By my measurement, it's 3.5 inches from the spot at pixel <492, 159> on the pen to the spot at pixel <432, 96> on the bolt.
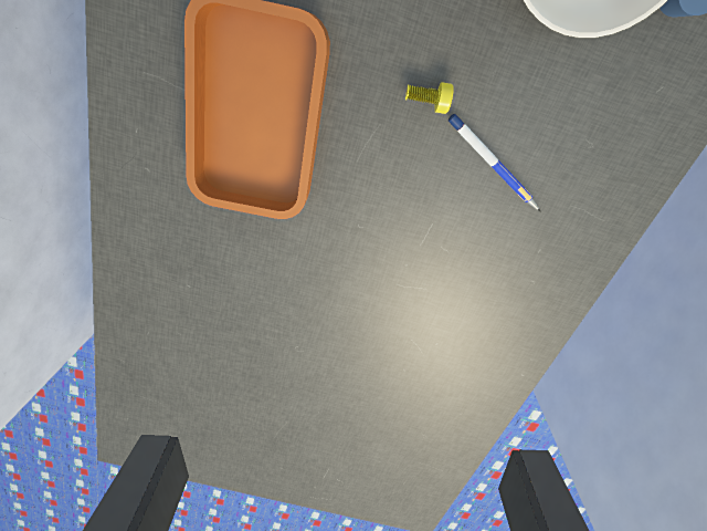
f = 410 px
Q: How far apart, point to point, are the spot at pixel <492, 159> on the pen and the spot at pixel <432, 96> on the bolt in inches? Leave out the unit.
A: 3.5
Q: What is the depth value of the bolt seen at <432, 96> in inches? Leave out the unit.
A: 15
